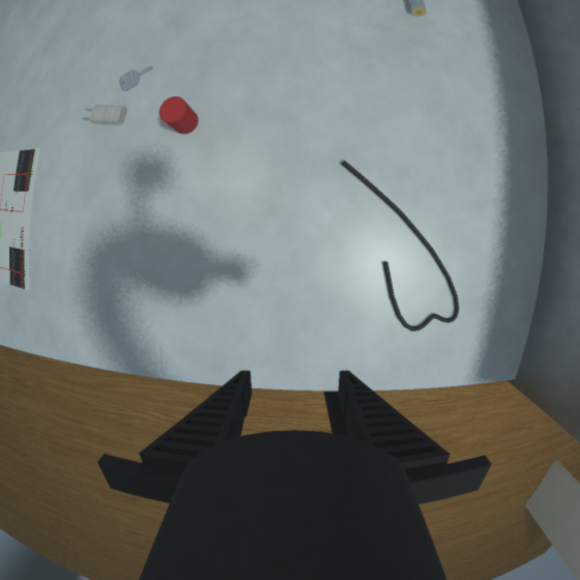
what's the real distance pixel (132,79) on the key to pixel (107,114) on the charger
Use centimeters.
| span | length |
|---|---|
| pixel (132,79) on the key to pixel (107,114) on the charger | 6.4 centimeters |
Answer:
6.4 centimeters
